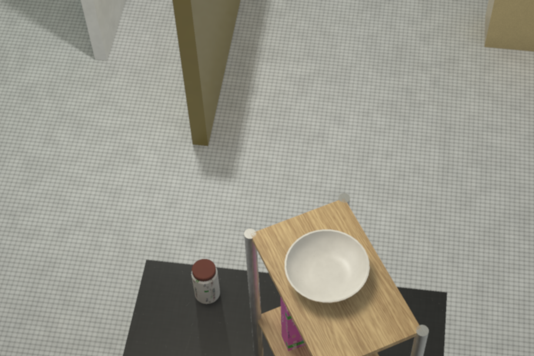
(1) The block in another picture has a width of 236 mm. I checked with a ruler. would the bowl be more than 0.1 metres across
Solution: Yes.
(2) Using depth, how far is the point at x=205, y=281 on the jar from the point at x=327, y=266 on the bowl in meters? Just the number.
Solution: 0.66
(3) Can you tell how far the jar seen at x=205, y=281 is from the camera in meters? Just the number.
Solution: 2.41
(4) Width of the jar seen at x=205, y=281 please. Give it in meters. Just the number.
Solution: 0.06
